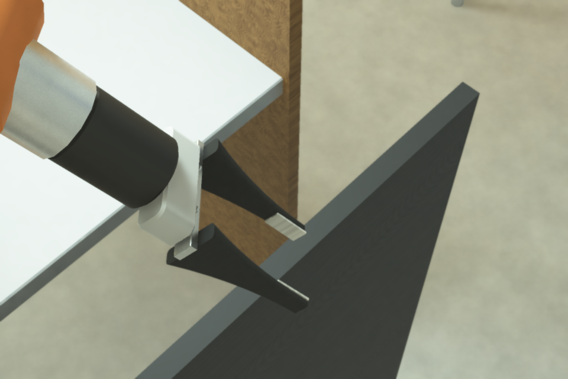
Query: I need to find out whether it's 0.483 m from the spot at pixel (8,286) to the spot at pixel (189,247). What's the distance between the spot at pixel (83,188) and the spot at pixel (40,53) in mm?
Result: It's about 481 mm.
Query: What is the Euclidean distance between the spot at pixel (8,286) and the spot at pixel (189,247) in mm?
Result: I get 417 mm.
